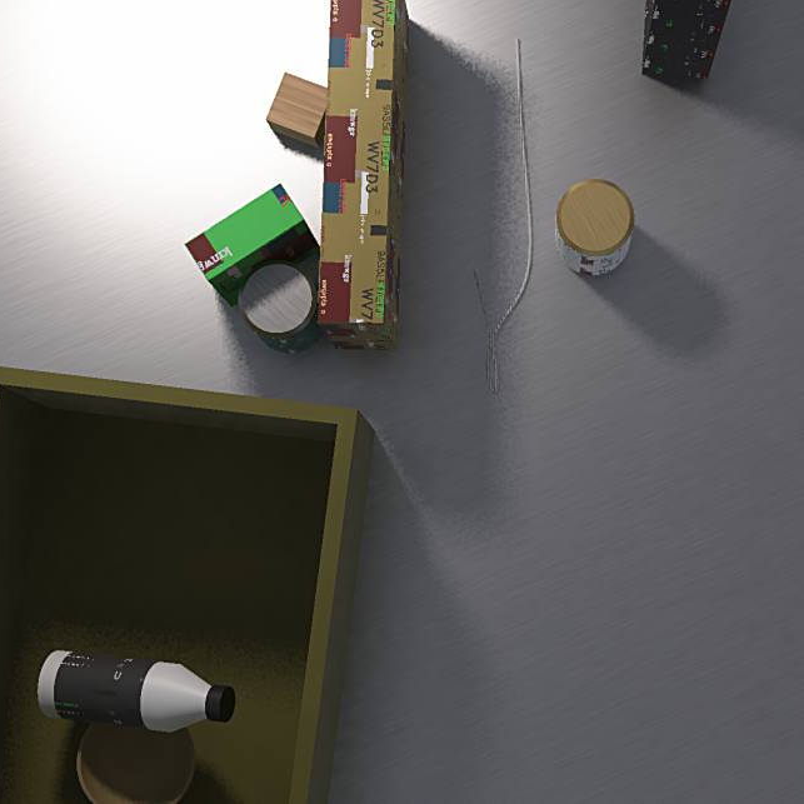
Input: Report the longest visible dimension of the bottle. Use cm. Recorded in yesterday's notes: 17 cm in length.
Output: 17 cm.
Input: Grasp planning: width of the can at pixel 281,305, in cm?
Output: 6 cm.
